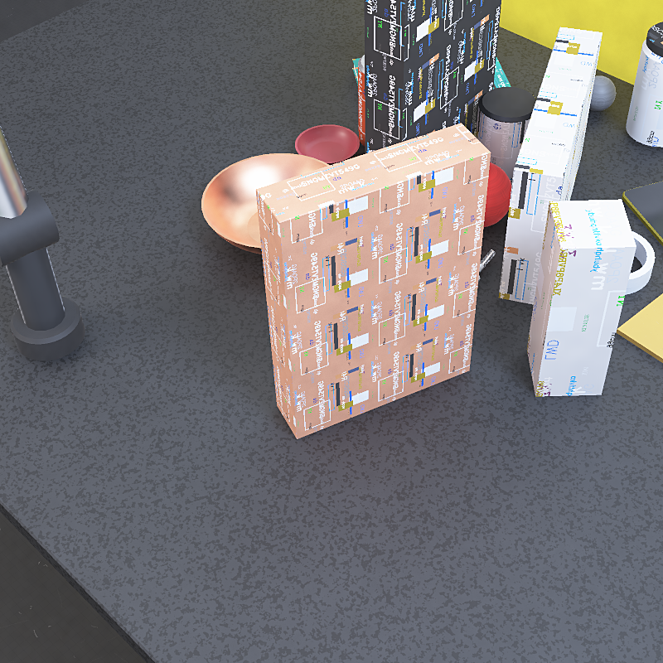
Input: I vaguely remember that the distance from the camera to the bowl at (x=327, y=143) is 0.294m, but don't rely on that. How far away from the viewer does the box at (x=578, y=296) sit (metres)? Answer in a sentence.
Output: In camera coordinates, the box at (x=578, y=296) has a depth of 1.021m.
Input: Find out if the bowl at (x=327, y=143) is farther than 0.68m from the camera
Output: yes
